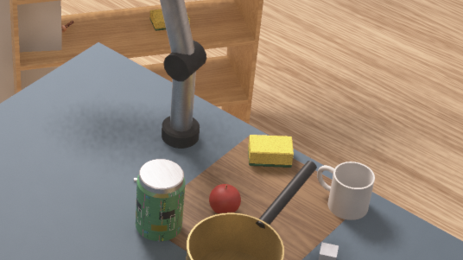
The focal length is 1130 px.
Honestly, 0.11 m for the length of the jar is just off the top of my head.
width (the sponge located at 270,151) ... 0.06 m
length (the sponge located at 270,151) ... 0.09 m
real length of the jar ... 0.15 m
